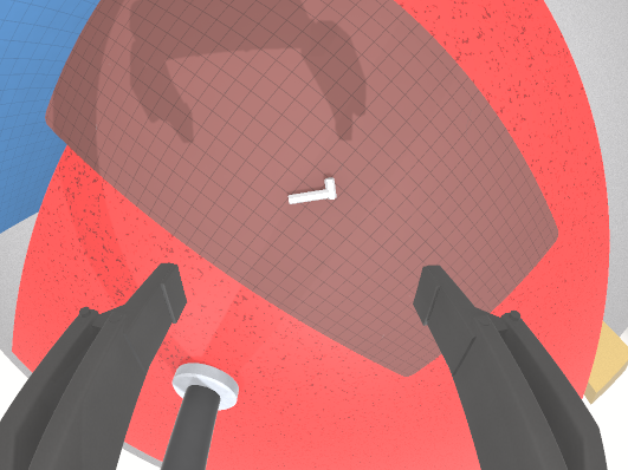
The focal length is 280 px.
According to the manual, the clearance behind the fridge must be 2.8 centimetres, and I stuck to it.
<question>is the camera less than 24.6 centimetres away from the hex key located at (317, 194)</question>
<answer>Yes</answer>
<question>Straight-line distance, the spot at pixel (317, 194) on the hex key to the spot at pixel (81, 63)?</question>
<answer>Around 25.5 centimetres</answer>
